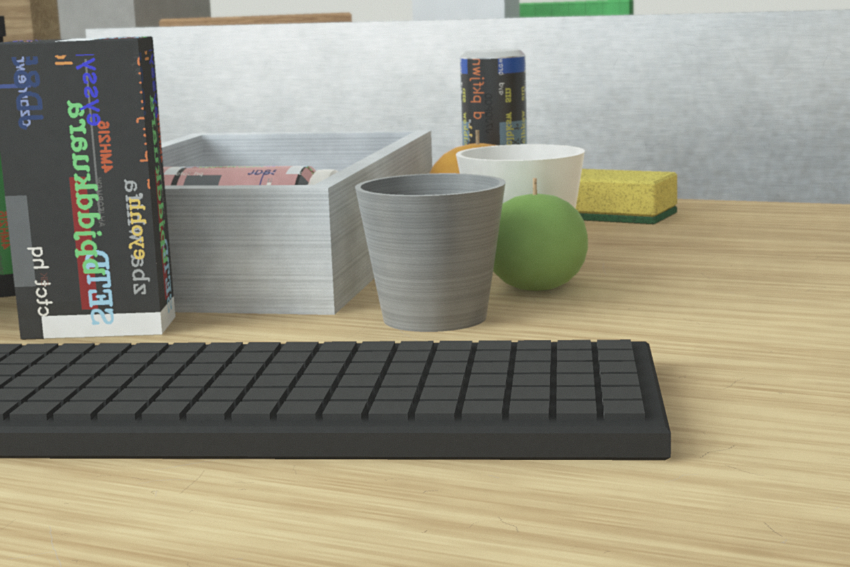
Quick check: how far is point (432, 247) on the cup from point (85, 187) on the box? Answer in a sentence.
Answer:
It's about 193 mm.
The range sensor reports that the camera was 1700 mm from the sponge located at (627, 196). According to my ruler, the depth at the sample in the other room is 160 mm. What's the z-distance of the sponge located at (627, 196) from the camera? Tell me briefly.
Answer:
1700 mm.
